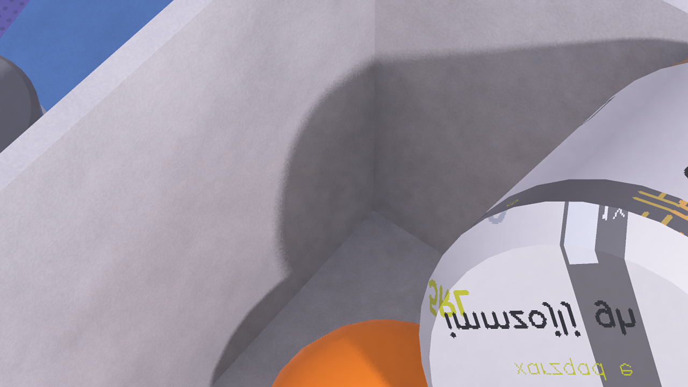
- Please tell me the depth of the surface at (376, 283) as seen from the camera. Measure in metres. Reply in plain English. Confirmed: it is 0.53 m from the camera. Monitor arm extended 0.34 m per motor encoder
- That's 0.53 m.
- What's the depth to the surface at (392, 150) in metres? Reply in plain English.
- The depth is 0.508 m.
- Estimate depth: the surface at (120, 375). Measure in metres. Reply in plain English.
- 0.44 m.
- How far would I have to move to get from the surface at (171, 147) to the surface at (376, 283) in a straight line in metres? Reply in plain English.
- 0.159 m
